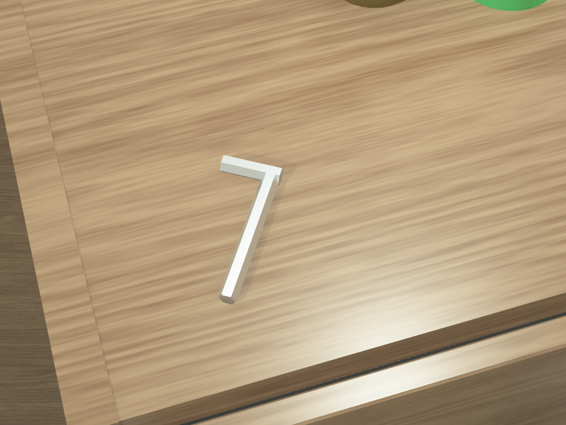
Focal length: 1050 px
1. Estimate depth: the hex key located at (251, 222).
roughly 38.4 cm
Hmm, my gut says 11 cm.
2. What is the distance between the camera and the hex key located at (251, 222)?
roughly 38.4 cm
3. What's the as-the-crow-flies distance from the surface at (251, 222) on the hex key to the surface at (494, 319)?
roughly 9.4 cm
